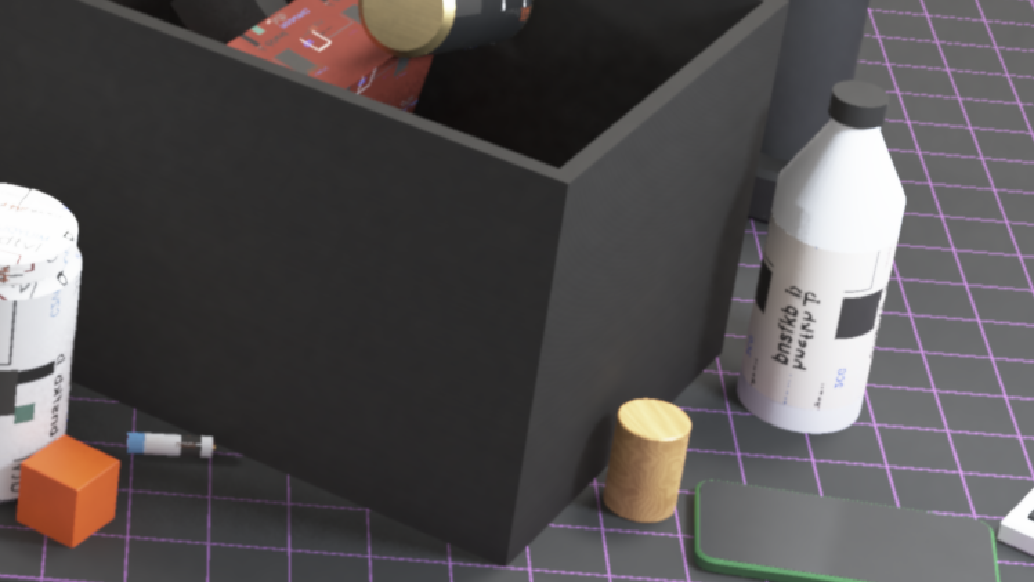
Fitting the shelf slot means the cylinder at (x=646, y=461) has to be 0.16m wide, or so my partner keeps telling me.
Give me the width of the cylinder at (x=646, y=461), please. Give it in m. 0.04m
